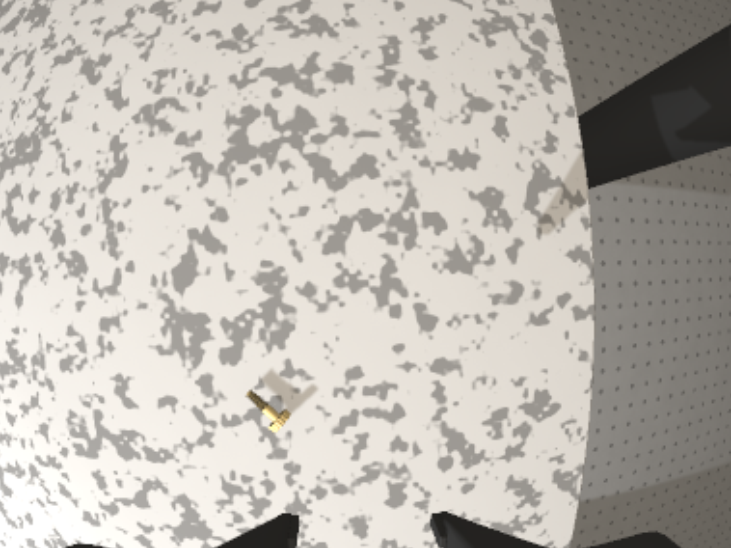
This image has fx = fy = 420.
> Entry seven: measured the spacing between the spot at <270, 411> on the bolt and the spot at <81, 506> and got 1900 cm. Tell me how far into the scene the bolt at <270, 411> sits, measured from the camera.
Roughly 18.1 cm.
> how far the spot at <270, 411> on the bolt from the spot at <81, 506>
That 1900 cm doesn't fit this picture. I'd estimate 14.4 cm.
